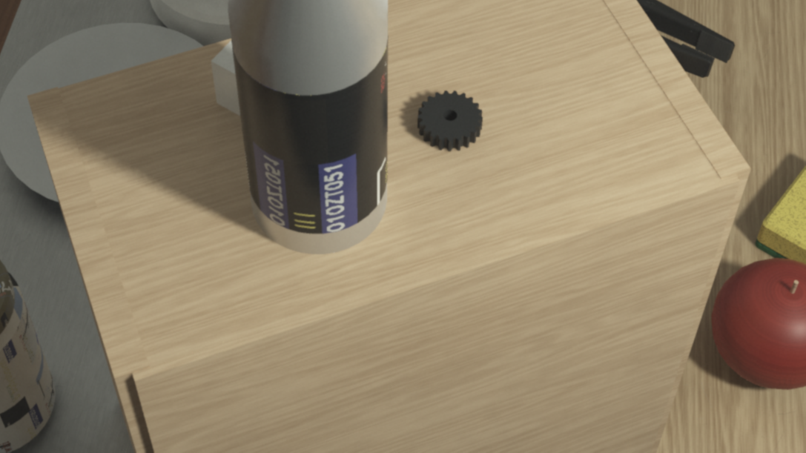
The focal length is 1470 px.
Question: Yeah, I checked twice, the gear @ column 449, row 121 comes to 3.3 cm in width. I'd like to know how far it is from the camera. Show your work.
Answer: True size ≈ 3.3 cm (given)
Edge pixels: (417, 121), (482, 121)
Size in pixels = 482 - 417 = 65 px
Distance from the camera = focal length × true size / size in pixels = 1470 × 3.3 / 65 = 74.6 cm
